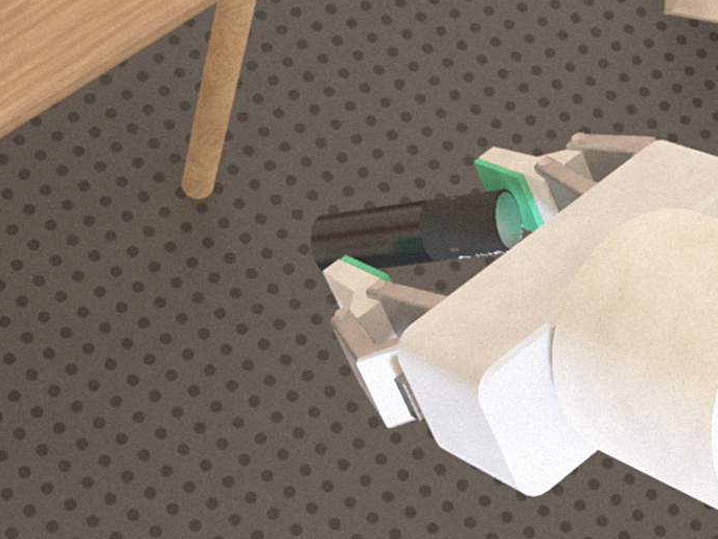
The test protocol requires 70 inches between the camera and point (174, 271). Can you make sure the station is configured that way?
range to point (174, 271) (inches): 77
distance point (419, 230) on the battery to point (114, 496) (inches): 47
